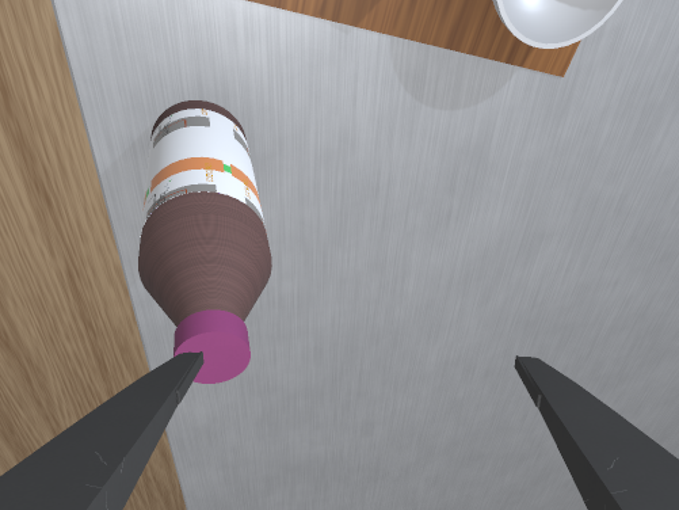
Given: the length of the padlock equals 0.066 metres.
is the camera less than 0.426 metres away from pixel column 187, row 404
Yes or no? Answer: No.
